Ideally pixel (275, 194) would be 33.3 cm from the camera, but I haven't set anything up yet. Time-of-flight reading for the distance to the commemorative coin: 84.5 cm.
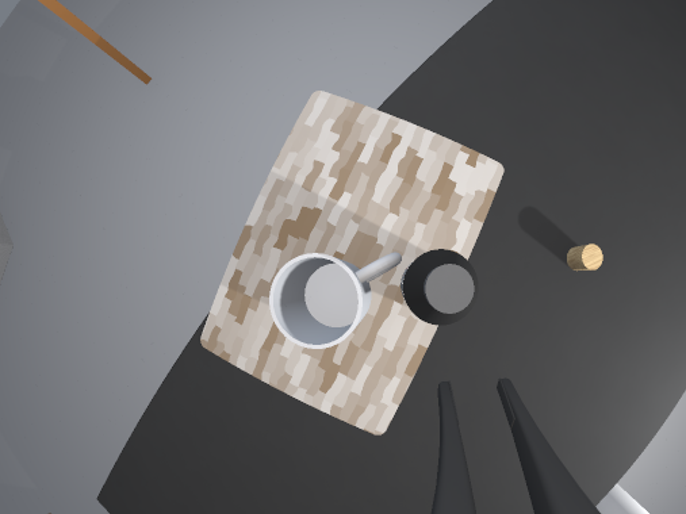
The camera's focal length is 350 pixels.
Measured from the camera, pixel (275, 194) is 35.9 cm away.
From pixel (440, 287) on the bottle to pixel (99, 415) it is 180.3 cm.
